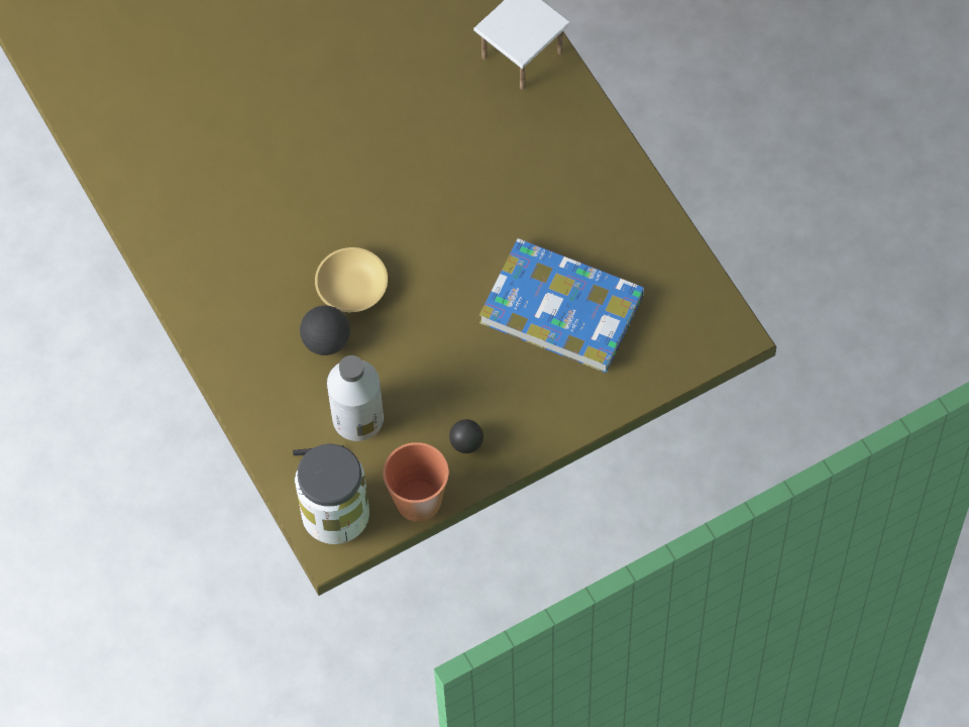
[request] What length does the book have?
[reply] 0.18 m.
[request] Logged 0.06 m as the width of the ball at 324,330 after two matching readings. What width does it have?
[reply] 0.06 m.
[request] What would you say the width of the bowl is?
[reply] 0.09 m.
